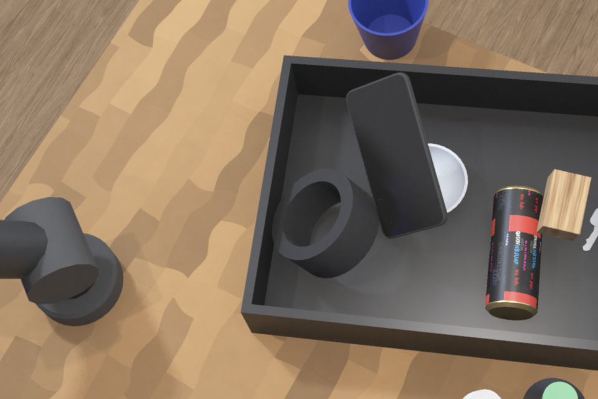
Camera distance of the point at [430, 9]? It's 235 cm away.
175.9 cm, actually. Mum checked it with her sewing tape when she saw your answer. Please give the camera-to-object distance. According to the information above, 175.9 cm.
